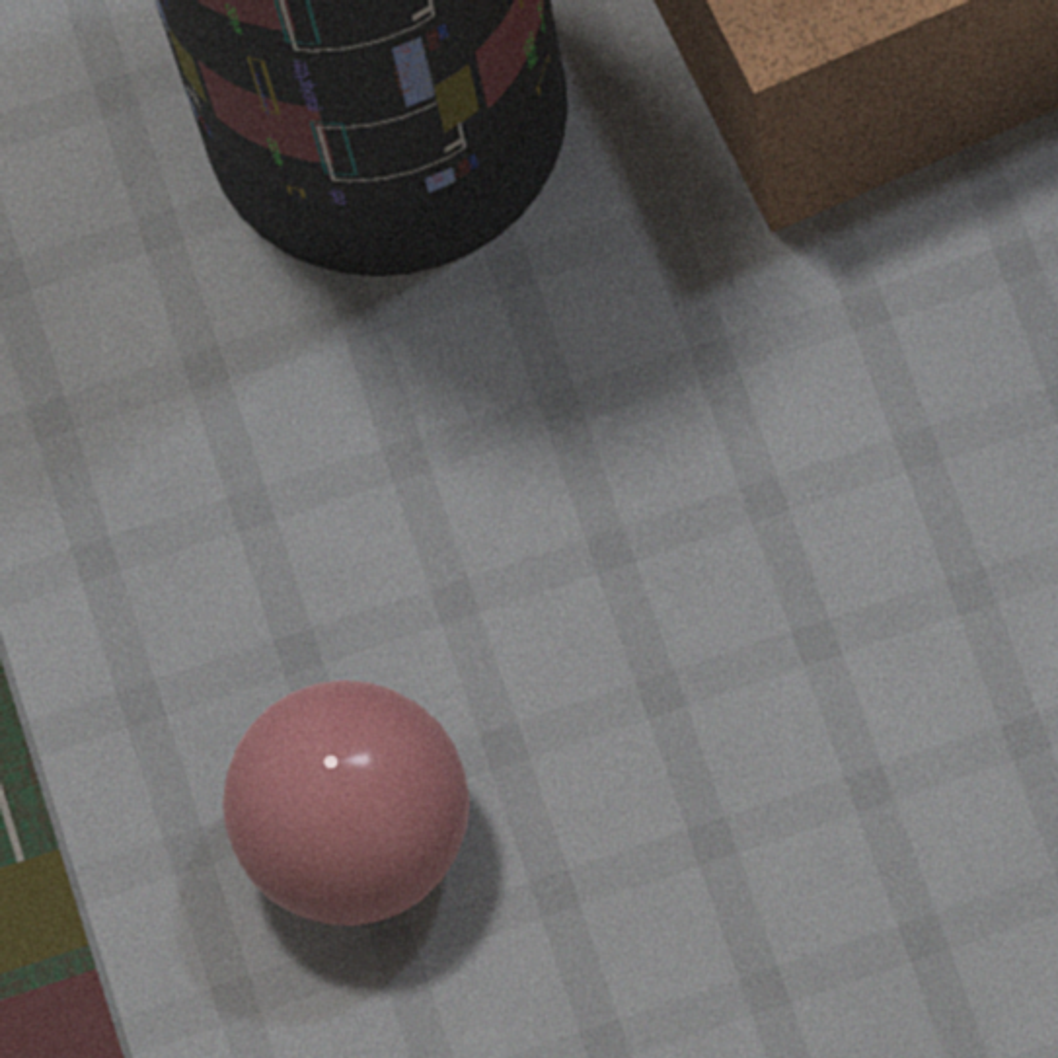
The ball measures 0.05 m across.
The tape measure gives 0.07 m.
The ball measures 0.07 m across.
